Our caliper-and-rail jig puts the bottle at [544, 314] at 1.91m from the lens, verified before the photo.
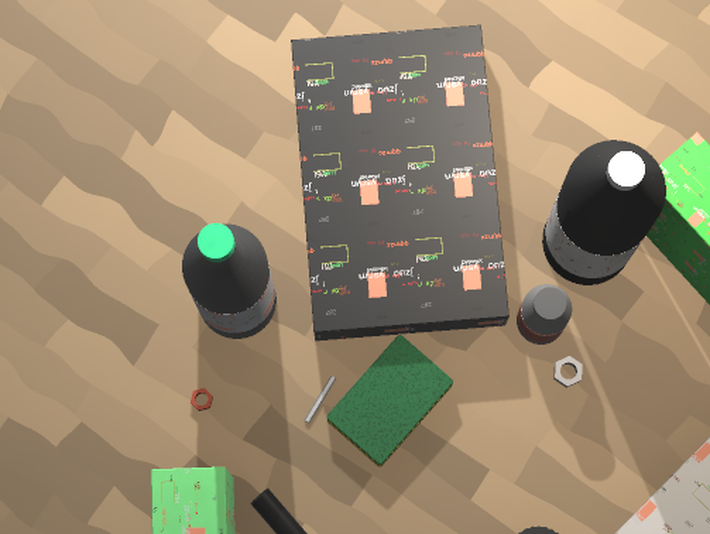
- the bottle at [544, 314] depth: 1.91m
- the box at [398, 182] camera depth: 1.98m
